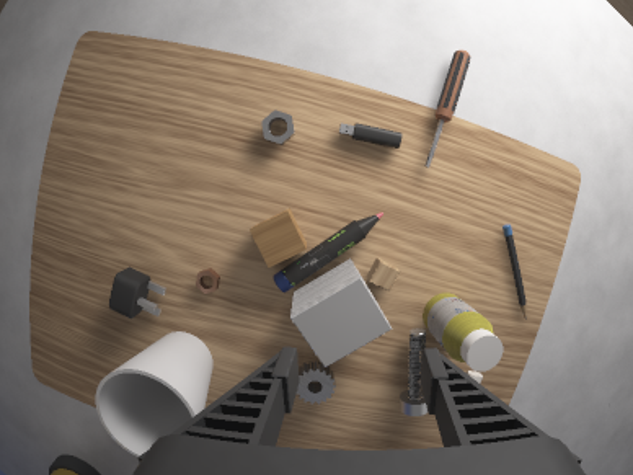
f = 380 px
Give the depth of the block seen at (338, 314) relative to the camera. Looks like 10.7 inches.
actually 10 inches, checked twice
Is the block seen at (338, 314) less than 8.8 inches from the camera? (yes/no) no
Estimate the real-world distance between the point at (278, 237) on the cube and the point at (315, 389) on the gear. 5.6 inches
